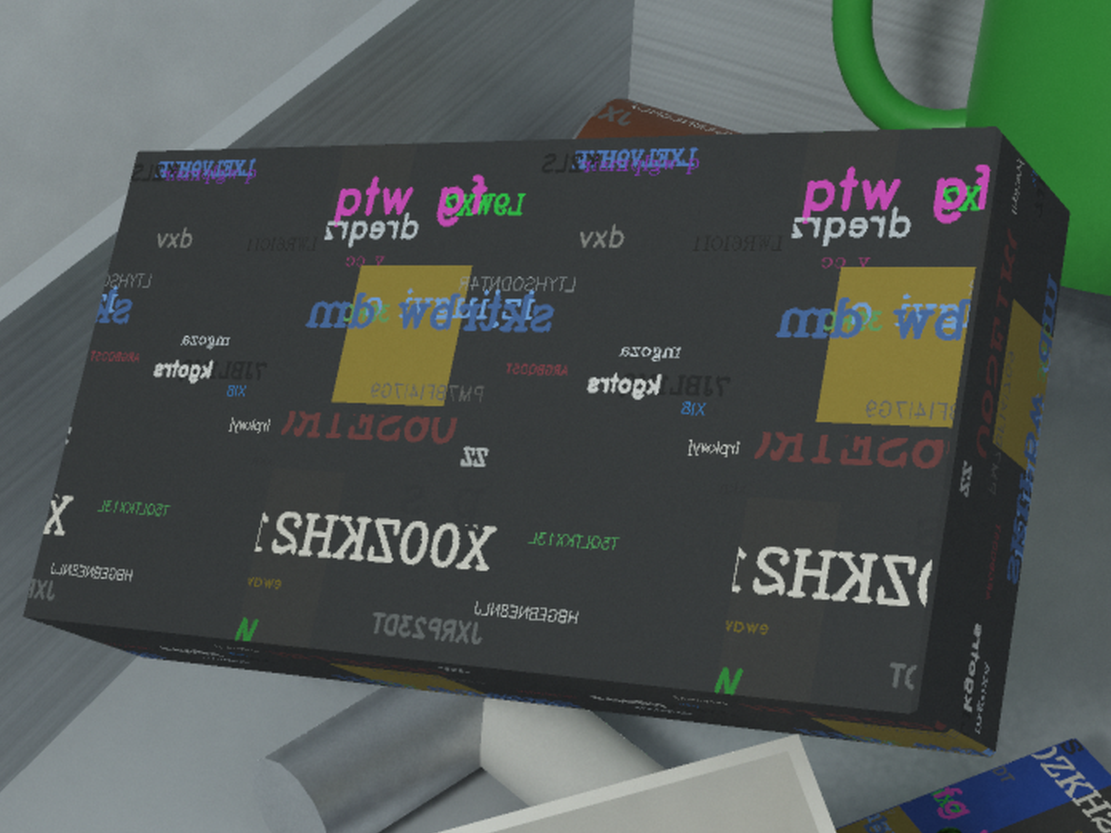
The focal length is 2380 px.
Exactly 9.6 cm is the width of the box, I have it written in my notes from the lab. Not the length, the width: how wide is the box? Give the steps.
Actual size ~ 9.6 cm (given)
There's nothing to calculate: the width is 9.6 cm.
